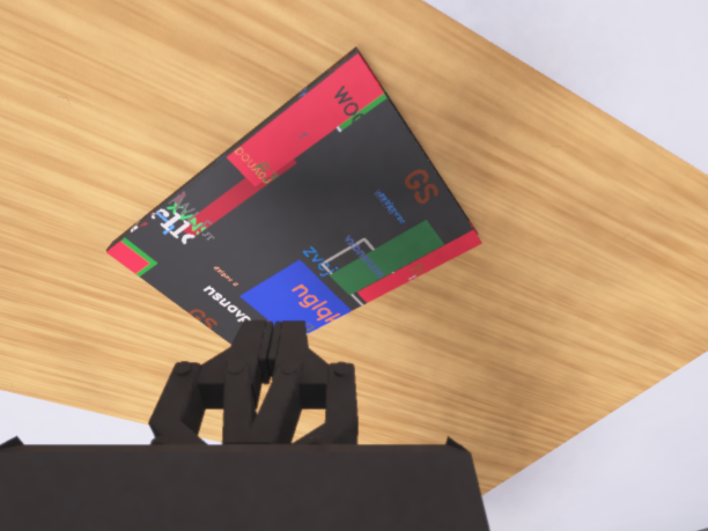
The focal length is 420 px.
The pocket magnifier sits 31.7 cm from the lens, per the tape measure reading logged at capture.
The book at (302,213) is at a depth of 22.7 cm.
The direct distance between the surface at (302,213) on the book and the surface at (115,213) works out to 10.9 cm.
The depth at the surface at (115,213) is 23.9 cm.
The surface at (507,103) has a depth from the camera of 20.1 cm.
